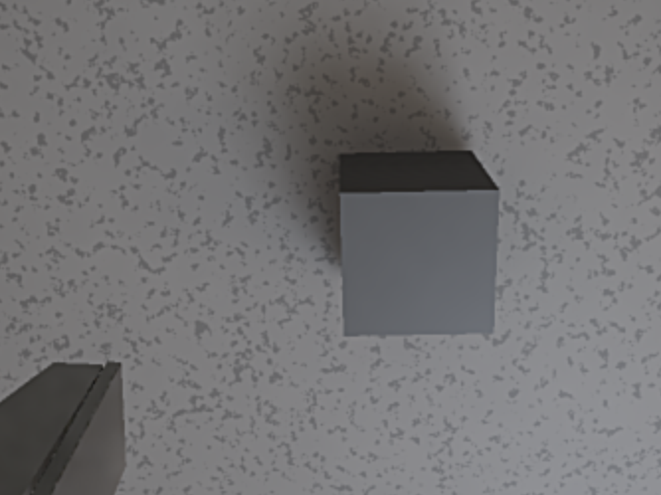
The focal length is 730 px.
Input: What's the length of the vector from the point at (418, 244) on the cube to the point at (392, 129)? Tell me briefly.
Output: 4 cm
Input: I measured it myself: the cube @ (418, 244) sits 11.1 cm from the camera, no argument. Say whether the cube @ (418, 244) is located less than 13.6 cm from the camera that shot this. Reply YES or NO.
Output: YES
